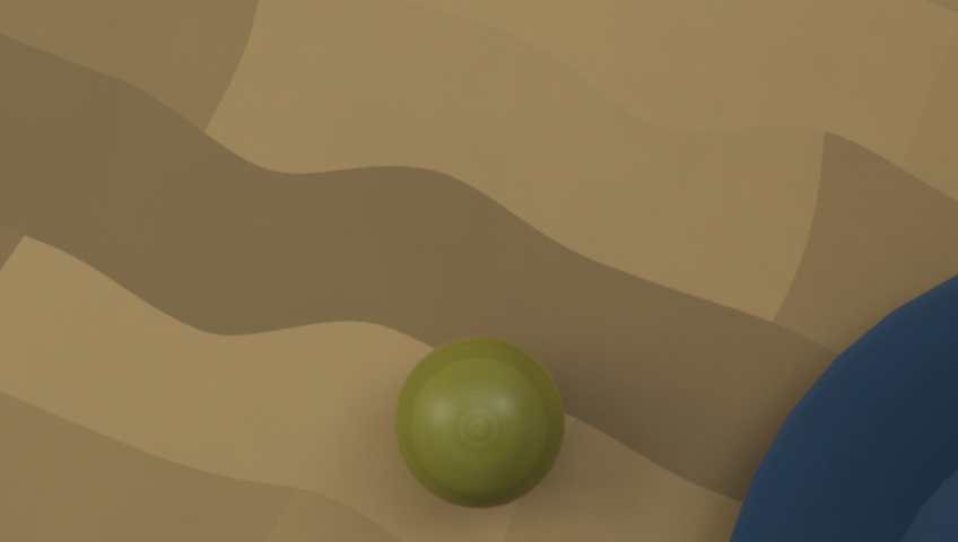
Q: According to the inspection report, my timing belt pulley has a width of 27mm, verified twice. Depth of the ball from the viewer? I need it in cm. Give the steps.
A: Physical size ≈ 3.5 cm
Opposite edges: (394, 422), (564, 422)
Size in pixels = 564 - 394 = 170 px
Focal length ≈ 1120 px
Distance from the camera = focal length × physical size / size in pixels = 1120 × 3.5 / 170 = 23.1 cm
